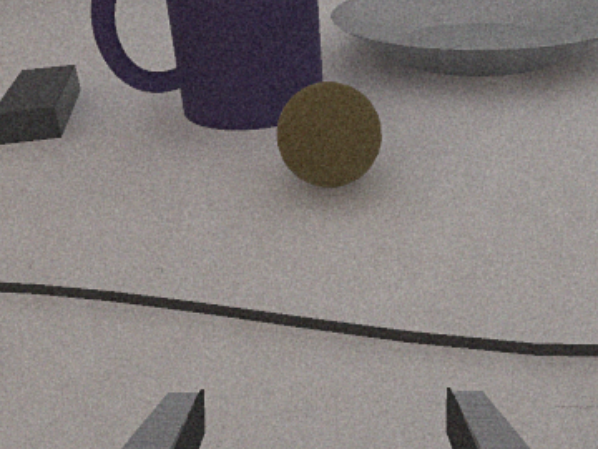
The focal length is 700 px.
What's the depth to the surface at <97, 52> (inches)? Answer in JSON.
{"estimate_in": 18.4}
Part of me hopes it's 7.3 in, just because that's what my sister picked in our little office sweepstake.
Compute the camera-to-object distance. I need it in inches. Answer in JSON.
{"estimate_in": 18.4}
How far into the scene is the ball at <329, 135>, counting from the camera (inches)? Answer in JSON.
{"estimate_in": 9.5}
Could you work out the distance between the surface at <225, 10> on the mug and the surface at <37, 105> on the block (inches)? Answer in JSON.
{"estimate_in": 4}
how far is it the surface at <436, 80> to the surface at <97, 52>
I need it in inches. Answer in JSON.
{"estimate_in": 9.2}
